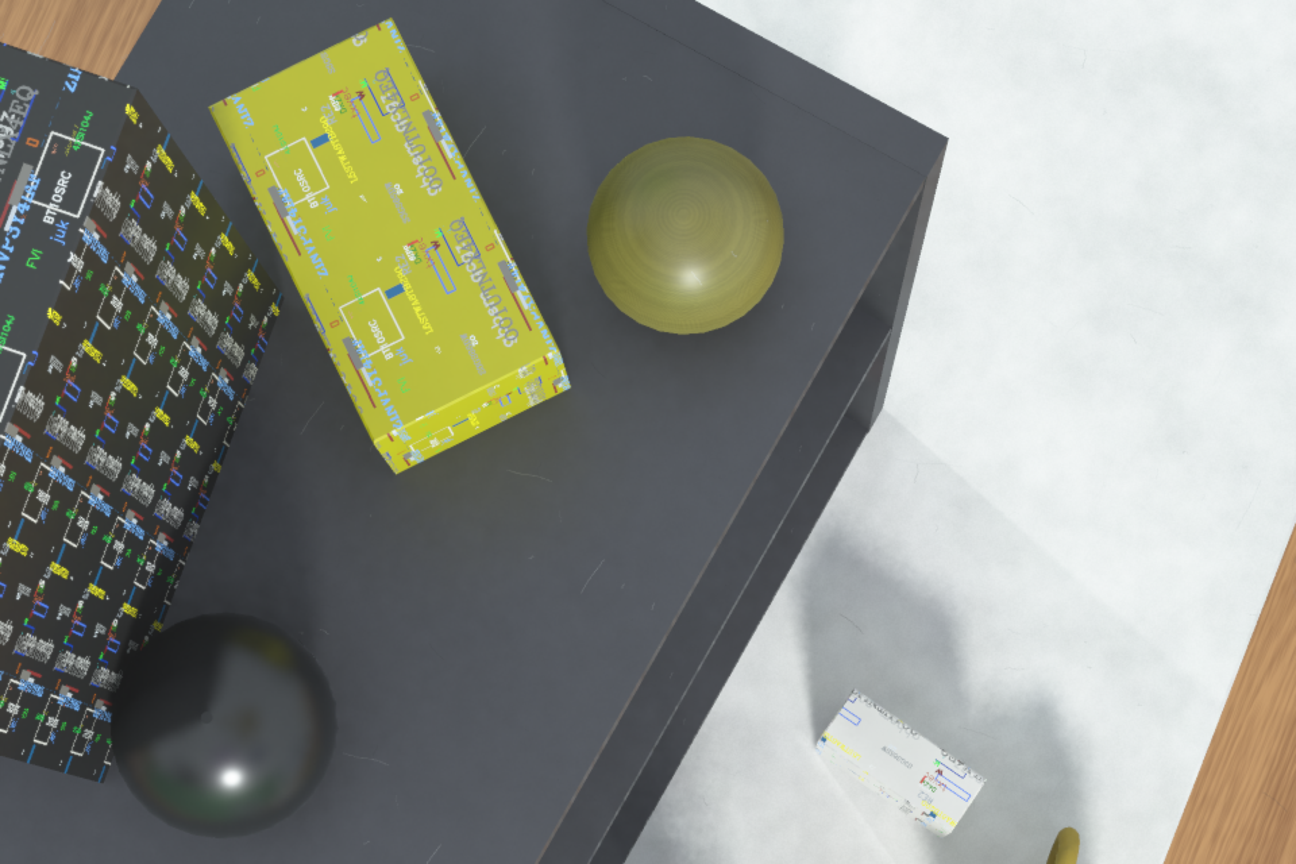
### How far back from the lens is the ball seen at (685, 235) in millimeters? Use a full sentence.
The camera sees the ball seen at (685, 235) at a depth of 1118 millimeters.

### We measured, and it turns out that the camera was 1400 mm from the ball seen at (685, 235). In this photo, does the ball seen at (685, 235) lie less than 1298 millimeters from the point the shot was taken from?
Nope.

